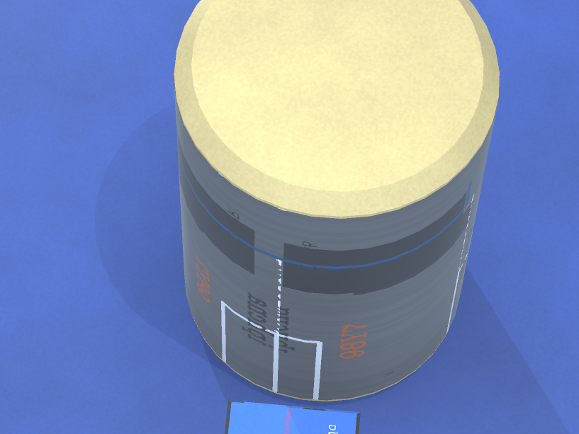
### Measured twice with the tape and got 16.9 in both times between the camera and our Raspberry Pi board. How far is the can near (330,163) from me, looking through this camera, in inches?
19 in

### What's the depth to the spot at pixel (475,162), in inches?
19.5 in

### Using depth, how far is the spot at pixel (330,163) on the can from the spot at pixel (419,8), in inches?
1.8 in

